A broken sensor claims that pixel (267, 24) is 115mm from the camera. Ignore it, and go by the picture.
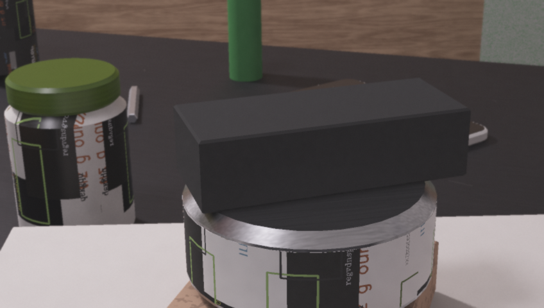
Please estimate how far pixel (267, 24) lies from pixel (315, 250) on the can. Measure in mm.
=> 2931mm.
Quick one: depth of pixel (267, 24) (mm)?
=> 3148mm.
